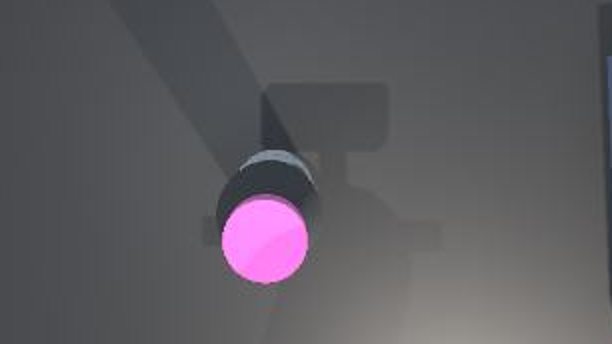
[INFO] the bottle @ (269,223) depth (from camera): 17.2 centimeters
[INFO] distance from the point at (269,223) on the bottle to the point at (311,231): 3.6 centimeters
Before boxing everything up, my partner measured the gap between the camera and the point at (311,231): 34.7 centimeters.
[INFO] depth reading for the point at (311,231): 34.7 centimeters
